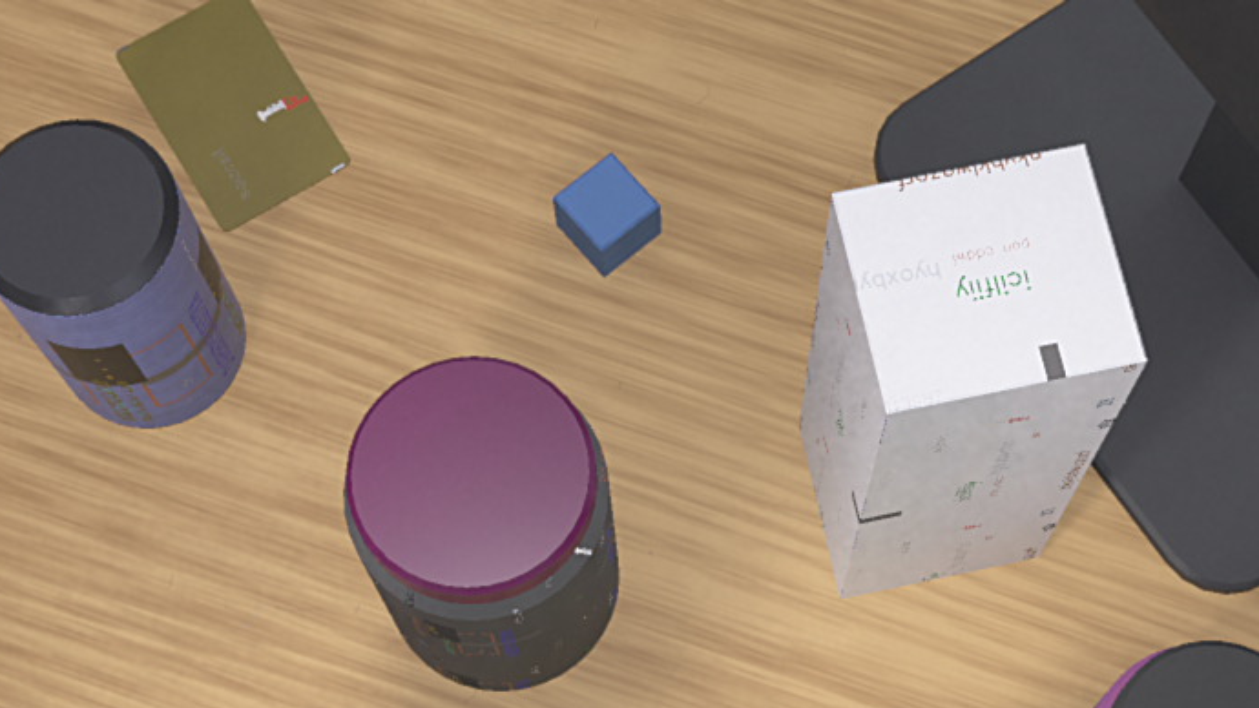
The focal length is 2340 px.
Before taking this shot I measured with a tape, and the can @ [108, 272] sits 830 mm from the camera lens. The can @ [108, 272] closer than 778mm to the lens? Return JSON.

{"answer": false}

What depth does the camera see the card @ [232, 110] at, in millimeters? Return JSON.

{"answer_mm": 1003}

